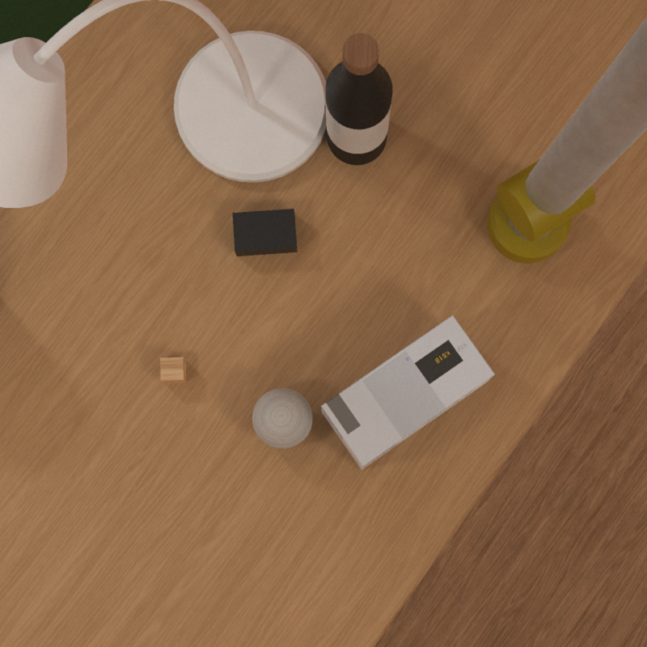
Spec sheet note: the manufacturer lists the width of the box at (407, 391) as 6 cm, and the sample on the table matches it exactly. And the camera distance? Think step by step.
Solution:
Physical span = 6.0 cm (given)
Endpoints: (385, 360), (428, 422)
Span in pixels = sqrt((428 - 385)^2 + (422 - 360)^2) = 75 px
Focal length ≈ 1250 px
Depth = focal length * physical span / span in pixels = 1250 * 6.0 / 75 = 100.0 cm
